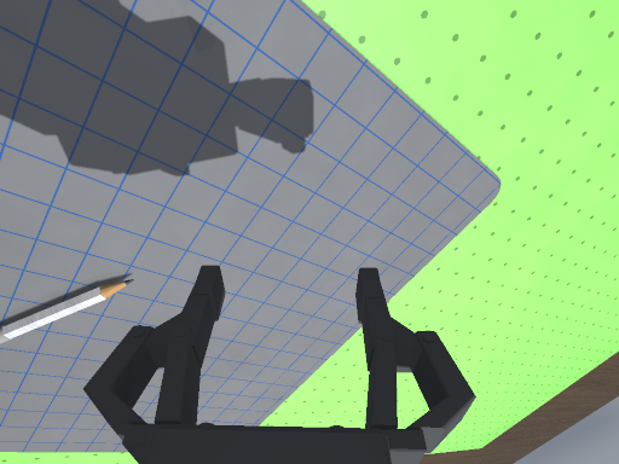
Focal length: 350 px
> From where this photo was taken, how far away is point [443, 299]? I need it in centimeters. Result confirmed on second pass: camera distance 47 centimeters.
47
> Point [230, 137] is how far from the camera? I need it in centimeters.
25.7
